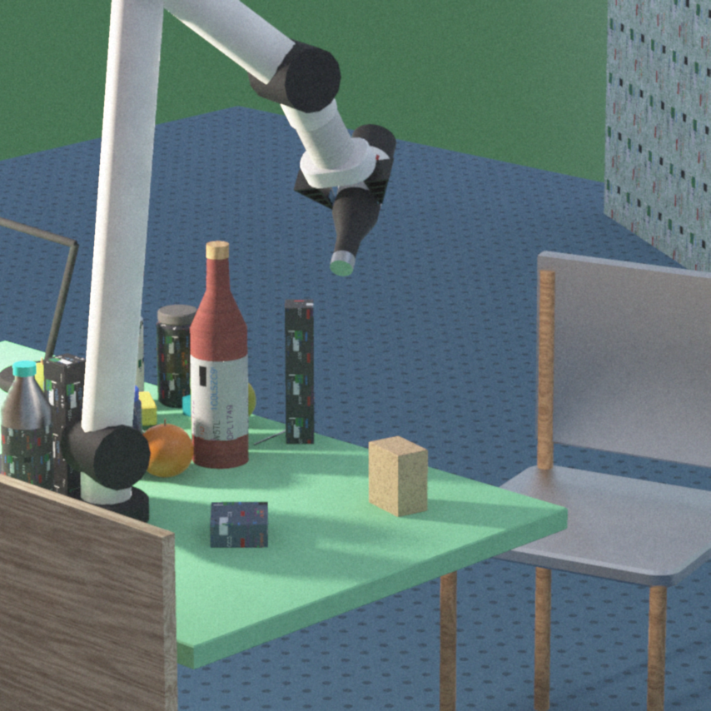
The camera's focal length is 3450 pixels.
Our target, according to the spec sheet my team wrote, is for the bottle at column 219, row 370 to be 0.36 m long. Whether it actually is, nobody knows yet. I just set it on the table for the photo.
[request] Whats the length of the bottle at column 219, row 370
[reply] Approx. 0.31 m.
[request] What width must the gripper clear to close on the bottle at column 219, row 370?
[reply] Approx. 0.07 m.
